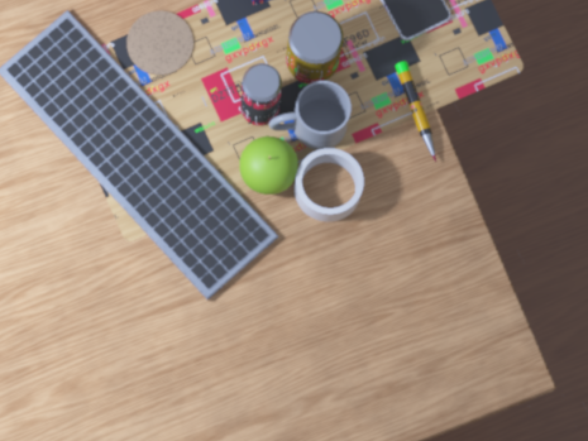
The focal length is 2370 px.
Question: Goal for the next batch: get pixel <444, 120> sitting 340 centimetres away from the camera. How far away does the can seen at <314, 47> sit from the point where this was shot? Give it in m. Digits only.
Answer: 3.19

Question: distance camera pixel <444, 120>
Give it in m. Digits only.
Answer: 4.1

